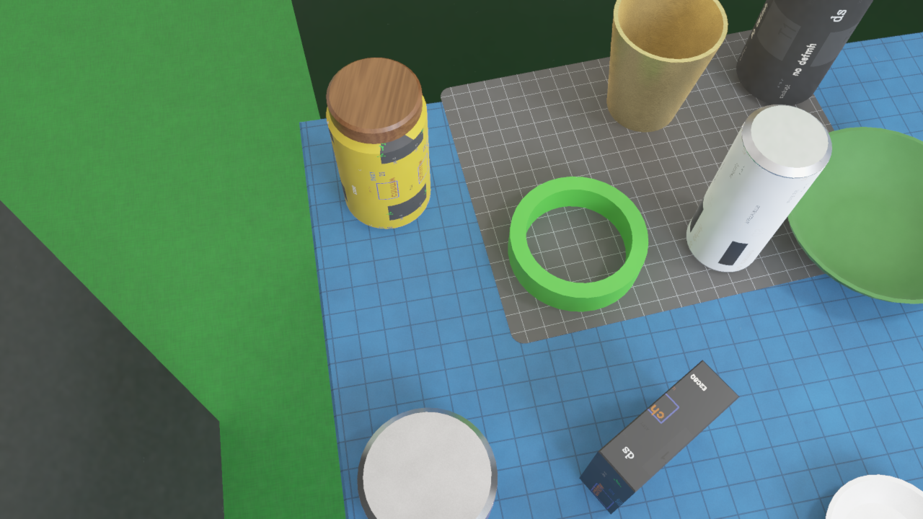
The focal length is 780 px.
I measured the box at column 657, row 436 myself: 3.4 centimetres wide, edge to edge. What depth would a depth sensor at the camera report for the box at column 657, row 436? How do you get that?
Physical span ≈ 3.4 cm (as stated)
Endpoints: (639, 416), (675, 456)
Apparent span = √((675 - 639)² + (456 - 416)²) = 54 px
Depth = focal length × physical span / apparent span = 780 × 3.4 / 54 = 49.1 cm
